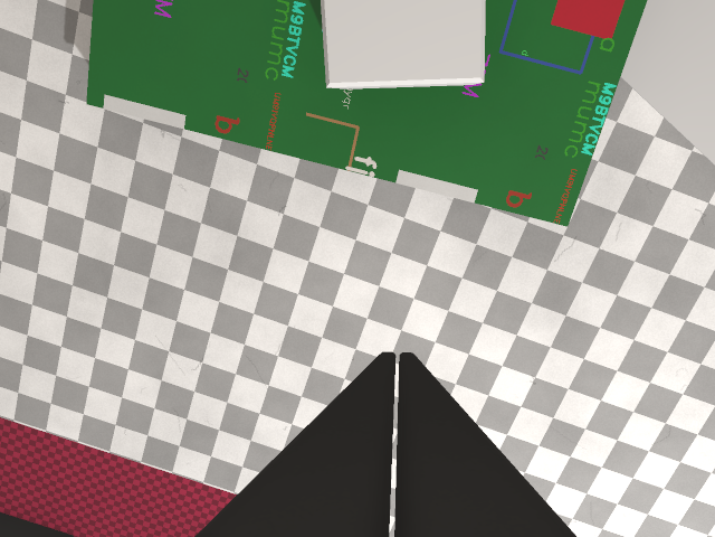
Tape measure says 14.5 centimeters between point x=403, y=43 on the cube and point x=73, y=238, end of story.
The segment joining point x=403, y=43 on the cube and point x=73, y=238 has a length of 14.5 centimeters.
